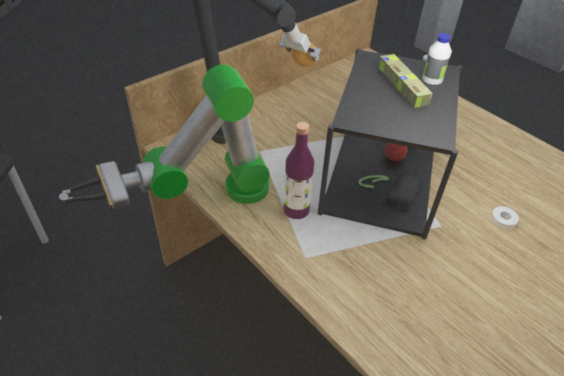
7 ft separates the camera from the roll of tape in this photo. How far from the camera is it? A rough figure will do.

7 ft

